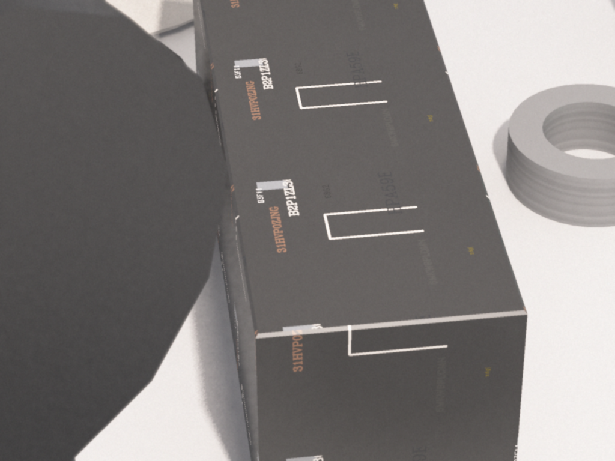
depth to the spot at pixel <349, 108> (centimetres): 58.4
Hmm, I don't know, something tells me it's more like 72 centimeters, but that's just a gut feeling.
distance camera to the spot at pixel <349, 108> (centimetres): 58.4
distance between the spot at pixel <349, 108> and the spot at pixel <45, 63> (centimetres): 27.6
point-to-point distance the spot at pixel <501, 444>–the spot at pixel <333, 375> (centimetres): 5.3
